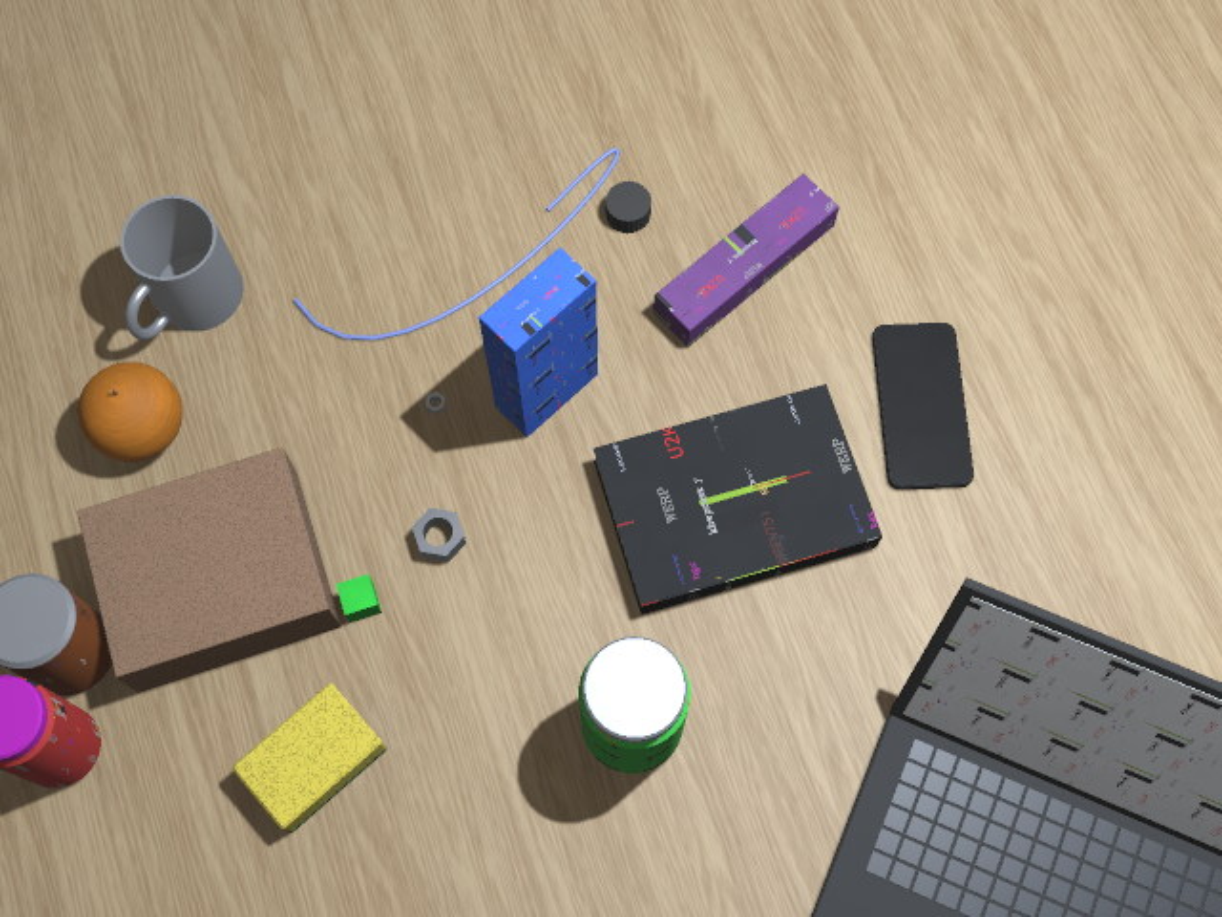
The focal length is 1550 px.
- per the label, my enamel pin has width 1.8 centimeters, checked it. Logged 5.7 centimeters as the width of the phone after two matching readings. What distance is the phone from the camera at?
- 107.2 centimeters
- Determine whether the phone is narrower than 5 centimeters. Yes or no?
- No
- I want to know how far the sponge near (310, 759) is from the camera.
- 96.8 centimeters
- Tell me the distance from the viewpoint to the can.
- 93.4 centimeters
